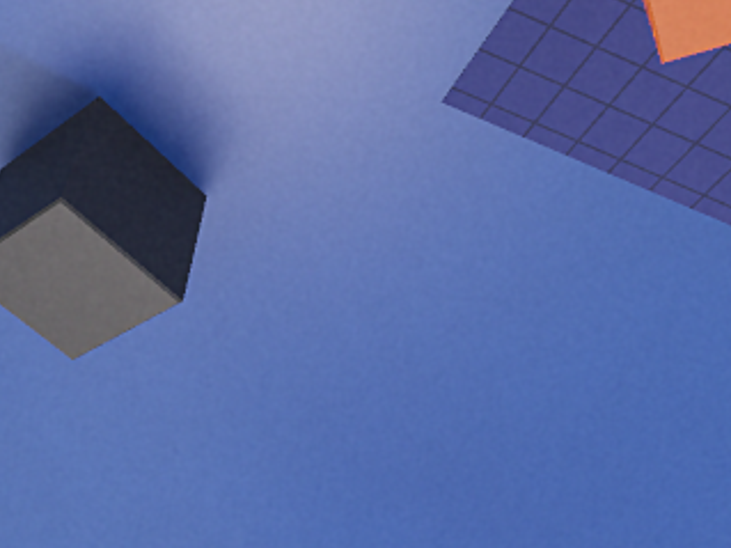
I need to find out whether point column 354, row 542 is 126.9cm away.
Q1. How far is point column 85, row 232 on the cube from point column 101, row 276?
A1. 1.1cm.

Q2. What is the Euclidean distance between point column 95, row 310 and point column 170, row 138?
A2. 3.9cm.

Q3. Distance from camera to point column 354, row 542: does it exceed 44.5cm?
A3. No.

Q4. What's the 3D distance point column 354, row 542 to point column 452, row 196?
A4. 13.7cm.

